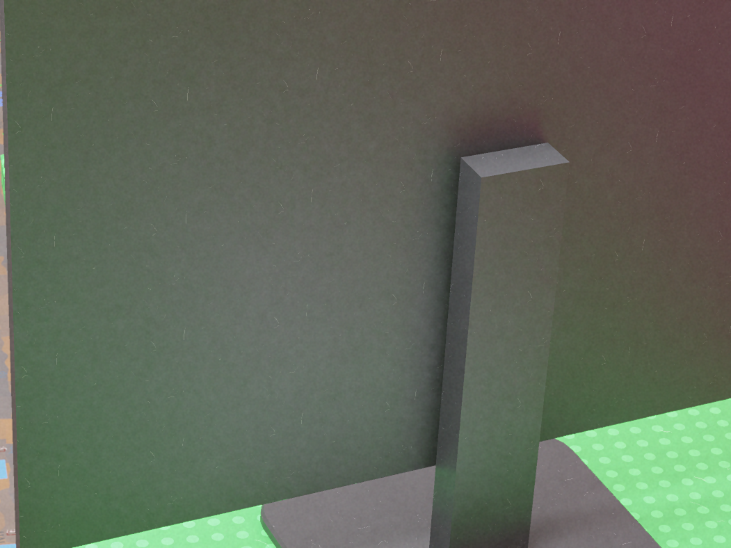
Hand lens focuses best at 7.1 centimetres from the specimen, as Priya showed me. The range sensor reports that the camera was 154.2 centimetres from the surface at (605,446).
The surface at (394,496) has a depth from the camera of 146.4 centimetres.
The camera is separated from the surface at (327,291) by 129 centimetres.
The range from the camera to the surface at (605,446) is 154.2 centimetres.
